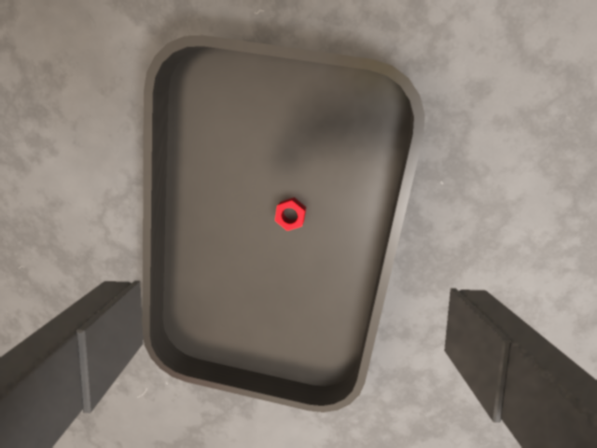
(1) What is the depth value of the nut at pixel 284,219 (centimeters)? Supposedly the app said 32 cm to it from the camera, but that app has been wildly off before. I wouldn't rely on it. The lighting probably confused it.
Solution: 25
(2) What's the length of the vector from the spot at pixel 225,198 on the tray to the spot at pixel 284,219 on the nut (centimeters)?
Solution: 4
